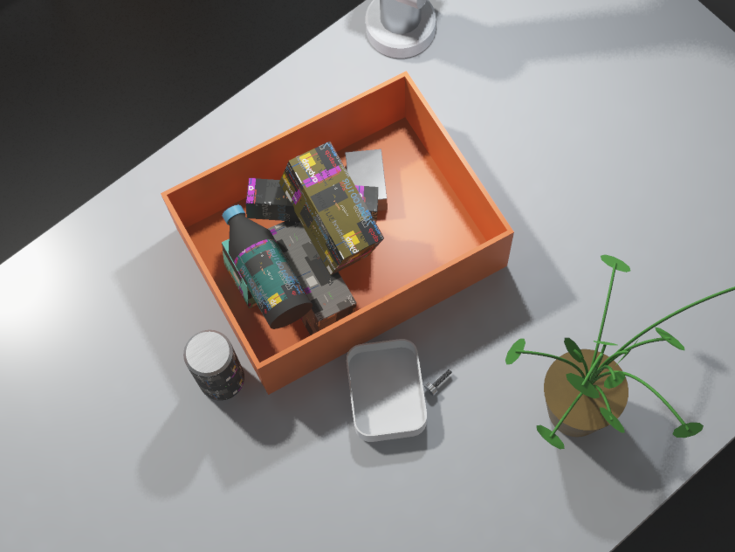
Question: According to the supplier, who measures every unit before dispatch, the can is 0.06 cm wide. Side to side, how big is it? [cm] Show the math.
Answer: 0.06 cm can't be right, so I'll go by the picture.
Depth ≈ 149.9 cm
Edge pixels: (193, 375), (236, 354)
Apparent size = √((236 − 193)² + (375 − 354)²) = 48 px
Focal length ≈ 1130 px
Real size = depth × apparent size ÷ focal length = 149.9 × 48 ÷ 1130 = 6.4 cm
